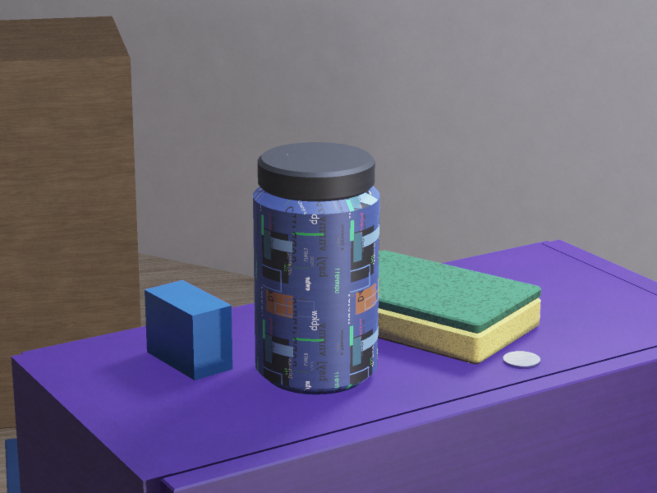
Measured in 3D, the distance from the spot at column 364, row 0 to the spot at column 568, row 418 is 329.7 cm.
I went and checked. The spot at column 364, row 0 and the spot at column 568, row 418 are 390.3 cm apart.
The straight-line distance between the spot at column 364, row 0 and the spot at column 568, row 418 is 390.3 cm.
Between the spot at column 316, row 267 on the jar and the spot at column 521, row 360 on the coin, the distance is 16.4 cm.
